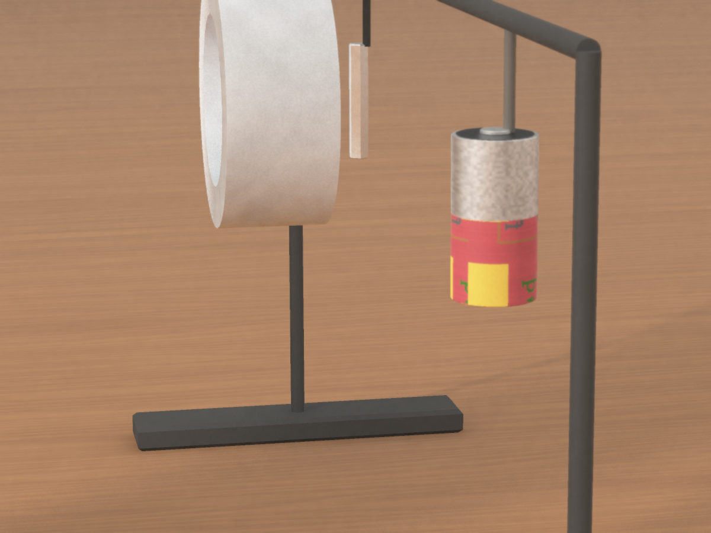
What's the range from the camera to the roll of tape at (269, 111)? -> Roughly 35.8 inches.
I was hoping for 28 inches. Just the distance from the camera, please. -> Roughly 35.8 inches.
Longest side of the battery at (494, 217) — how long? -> Roughly 2.1 inches.
